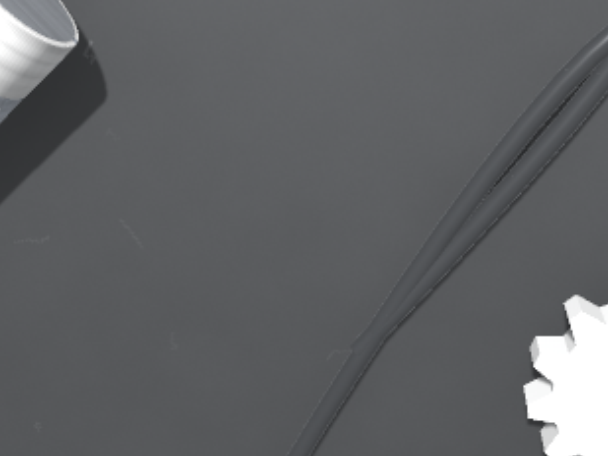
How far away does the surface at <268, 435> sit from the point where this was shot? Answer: 23.1 centimetres.
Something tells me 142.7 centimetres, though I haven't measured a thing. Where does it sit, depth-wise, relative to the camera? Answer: 23.1 centimetres.
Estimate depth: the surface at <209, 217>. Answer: 21.2 centimetres.
